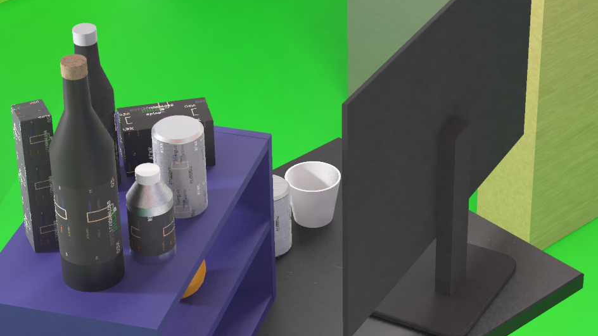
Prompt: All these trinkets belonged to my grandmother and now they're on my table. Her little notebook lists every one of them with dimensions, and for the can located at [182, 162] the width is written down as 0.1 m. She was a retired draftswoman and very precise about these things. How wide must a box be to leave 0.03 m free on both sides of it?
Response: That would be 0.16 m.

